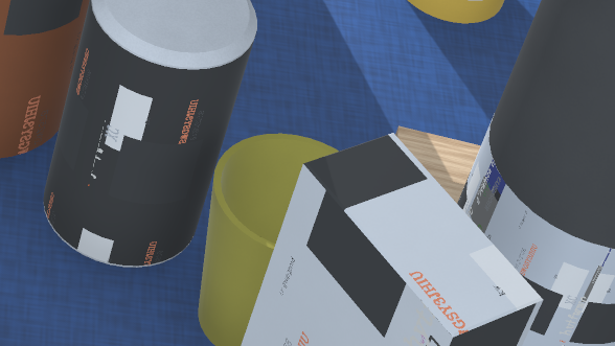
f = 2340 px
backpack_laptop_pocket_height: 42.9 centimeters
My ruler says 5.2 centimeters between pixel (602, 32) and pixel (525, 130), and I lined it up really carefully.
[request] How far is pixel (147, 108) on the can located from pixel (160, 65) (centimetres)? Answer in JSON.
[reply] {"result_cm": 2.1}
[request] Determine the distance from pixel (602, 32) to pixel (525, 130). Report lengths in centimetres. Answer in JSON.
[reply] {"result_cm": 5.2}
